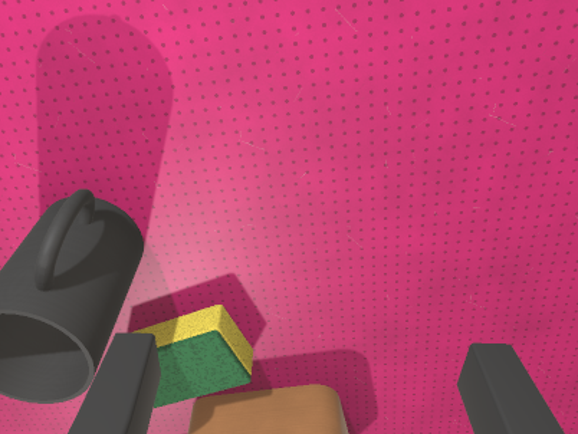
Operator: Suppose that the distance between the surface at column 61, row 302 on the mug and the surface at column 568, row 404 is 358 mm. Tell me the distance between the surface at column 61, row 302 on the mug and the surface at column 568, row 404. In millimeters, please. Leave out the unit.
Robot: 358
